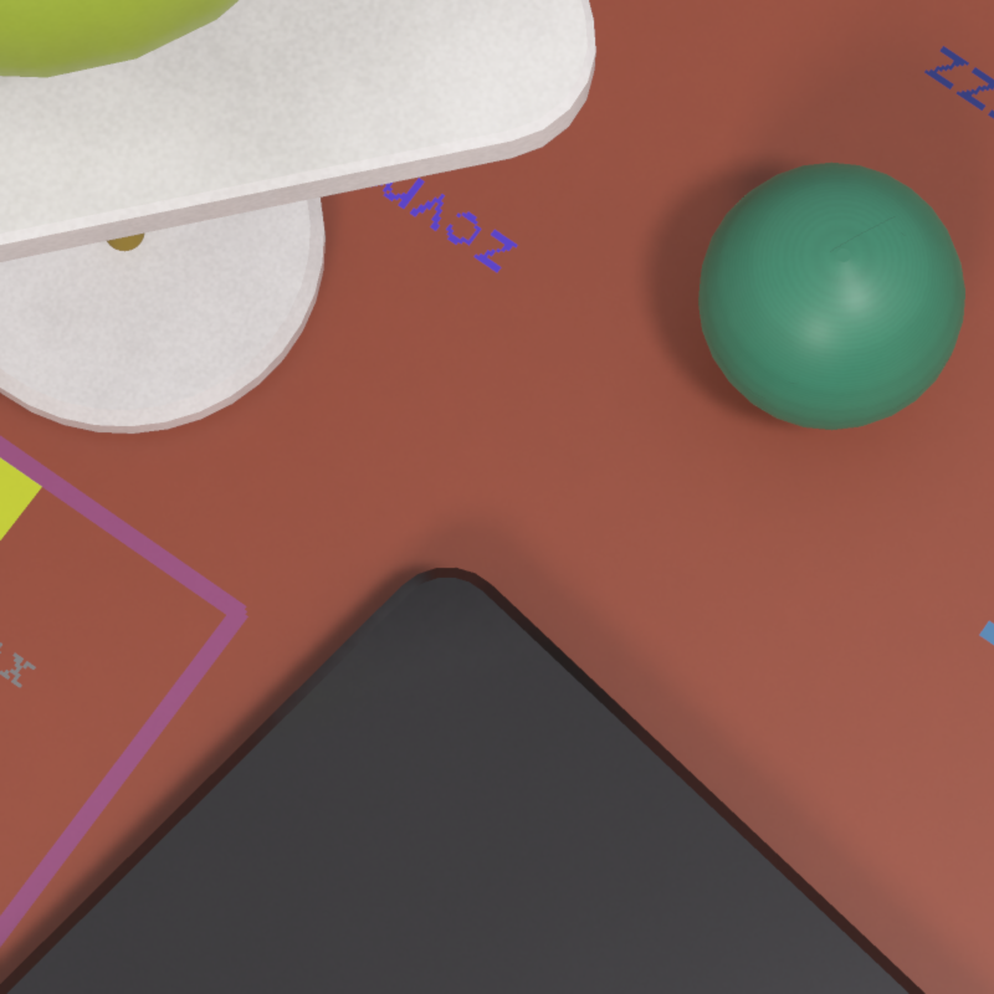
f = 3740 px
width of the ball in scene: 39 millimeters.
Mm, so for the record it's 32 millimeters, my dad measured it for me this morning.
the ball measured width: 32 millimeters.
